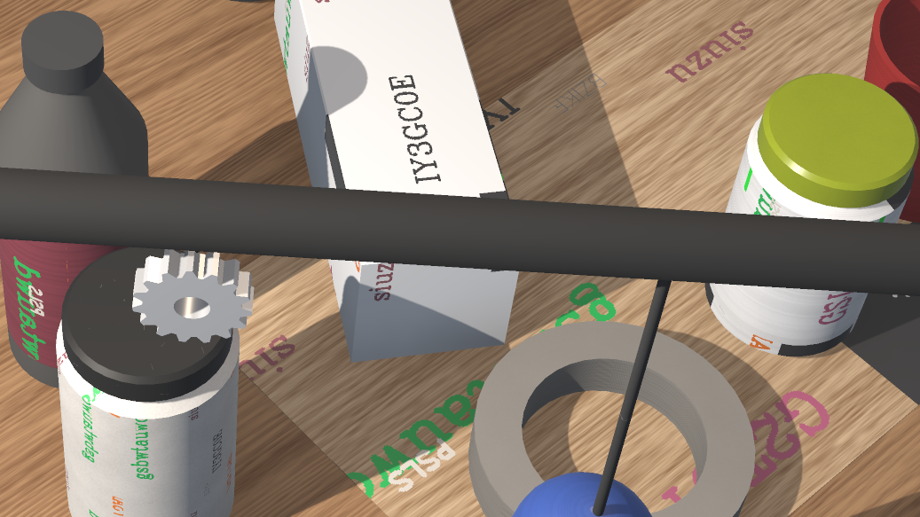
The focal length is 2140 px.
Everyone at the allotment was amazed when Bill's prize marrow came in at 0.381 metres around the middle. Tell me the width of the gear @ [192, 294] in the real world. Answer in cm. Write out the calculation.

Depth: about 50.2 cm
Edge pixels: (133, 292), (252, 300)
Size in the image = sqrt((252 - 133)^2 + (300 - 292)^2) = 119 px
Actual size = depth * size in the image / focal length = 50.2 * 119 / 2140 = 2.8 cm
